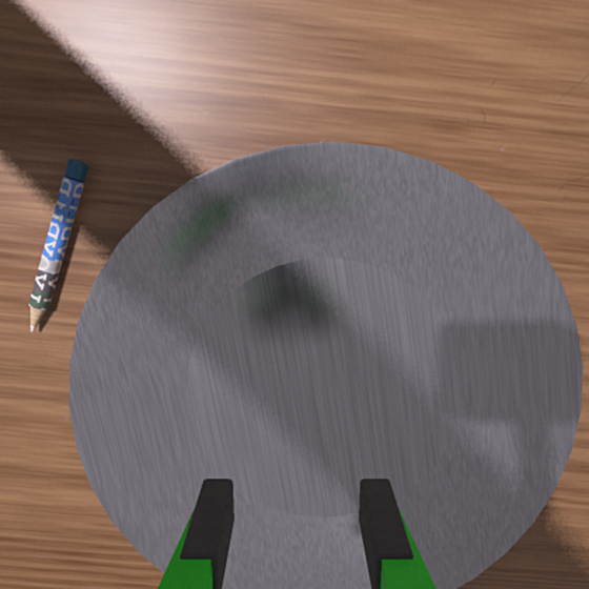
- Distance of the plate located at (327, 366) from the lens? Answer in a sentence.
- It's about 25 centimeters away.
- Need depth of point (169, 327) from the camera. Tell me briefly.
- Approximately 24 centimeters.
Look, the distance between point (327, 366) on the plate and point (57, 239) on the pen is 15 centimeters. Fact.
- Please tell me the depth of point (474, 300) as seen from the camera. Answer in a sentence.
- It's 24.4 centimeters away.
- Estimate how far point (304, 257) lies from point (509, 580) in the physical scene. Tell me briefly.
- Straight line: 23 centimeters.
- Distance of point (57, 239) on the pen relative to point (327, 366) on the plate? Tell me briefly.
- From what you told me, 15 centimeters.
